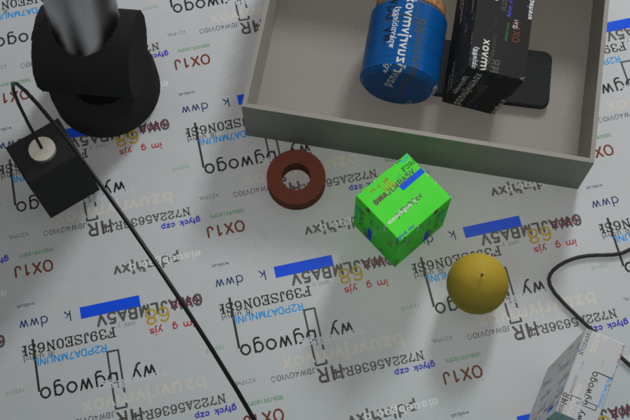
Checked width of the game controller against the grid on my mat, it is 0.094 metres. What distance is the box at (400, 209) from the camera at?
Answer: 1.086 metres from the camera.
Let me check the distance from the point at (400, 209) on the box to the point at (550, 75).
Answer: Looks like 0.28 metres.
